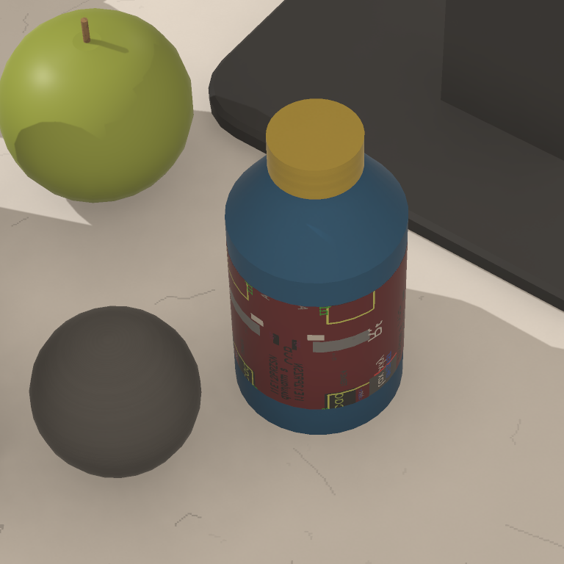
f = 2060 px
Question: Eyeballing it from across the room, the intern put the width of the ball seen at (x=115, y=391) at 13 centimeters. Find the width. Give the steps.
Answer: Depth ≈ 67.0 cm
Edge pixels: (47, 340), (183, 443)
Size in the image = √((183 - 47)² + (443 - 340)²) = 171 px
Physical size = depth × size in the image / focal length = 67.0 × 171 / 2060 = 5.6 cm
